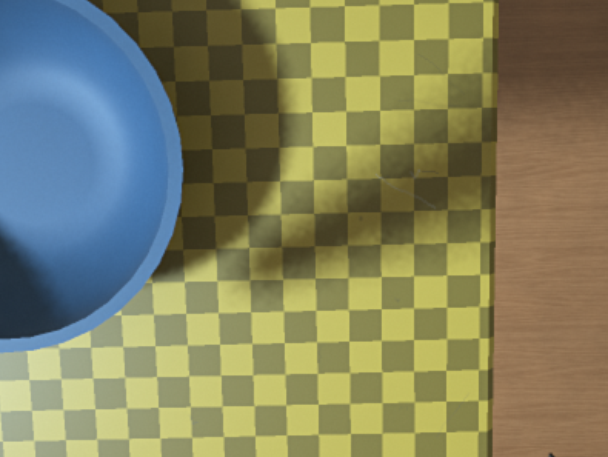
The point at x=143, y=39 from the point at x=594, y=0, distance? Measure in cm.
It's about 73.9 cm.
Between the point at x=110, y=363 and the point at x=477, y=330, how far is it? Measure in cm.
Straight line: 9.6 cm.
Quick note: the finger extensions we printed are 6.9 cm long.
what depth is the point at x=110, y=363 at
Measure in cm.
Roughly 17.8 cm.
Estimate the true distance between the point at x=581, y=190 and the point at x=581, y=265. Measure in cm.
Approximately 8.9 cm.
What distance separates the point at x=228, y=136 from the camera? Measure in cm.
Looks like 17.1 cm.
